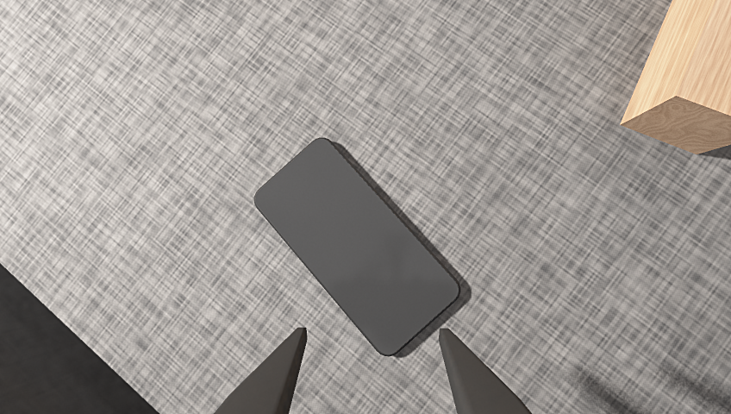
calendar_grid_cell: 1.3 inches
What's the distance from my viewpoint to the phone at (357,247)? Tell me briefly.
9.4 inches.

